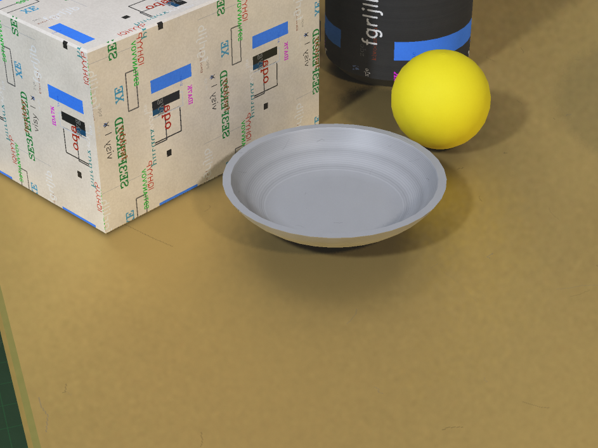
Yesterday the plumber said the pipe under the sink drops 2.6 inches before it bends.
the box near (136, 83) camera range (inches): 18.3
